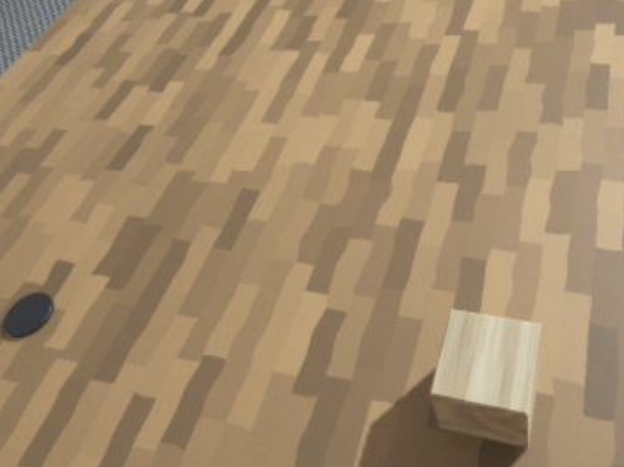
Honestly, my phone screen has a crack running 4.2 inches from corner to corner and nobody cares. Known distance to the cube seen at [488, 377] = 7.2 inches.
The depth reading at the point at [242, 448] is 8.8 inches.
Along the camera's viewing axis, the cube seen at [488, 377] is 7.2 inches out.
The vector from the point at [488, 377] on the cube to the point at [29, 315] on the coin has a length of 7.6 inches.
